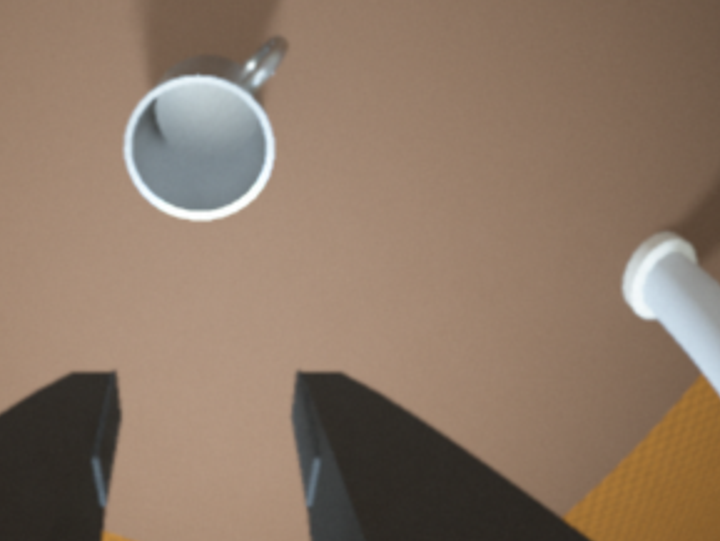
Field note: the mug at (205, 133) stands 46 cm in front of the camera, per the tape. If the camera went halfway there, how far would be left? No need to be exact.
23 cm

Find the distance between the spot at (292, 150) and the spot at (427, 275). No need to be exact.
~19 cm

